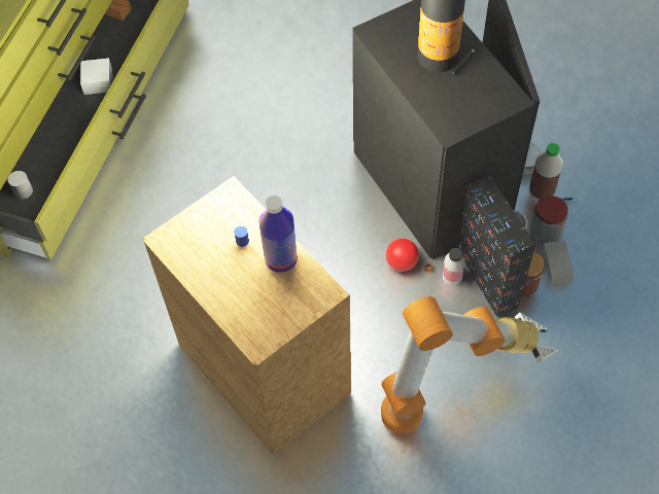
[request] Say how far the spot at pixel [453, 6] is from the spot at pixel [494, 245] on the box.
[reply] 0.53 m.
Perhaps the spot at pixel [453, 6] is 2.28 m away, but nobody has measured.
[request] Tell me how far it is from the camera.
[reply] 2.11 m.
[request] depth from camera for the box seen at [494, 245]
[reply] 2.32 m.
